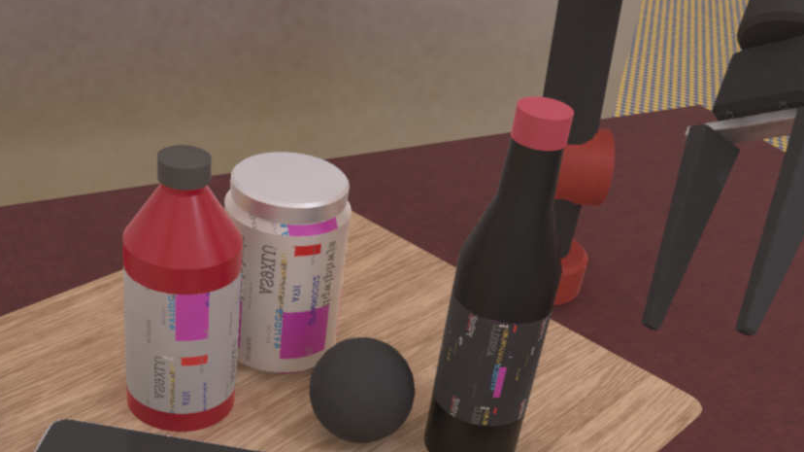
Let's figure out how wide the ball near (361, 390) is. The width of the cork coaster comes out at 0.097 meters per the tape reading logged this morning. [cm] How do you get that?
Depth ≈ 64.6 cm
Endpoints: (310, 390), (415, 390)
Size in pixels = 415 − 310 = 105 px
Focal length ≈ 1050 px
Actual size = depth × size in pixels / focal length = 64.6 × 105 / 1050 = 6.5 cm
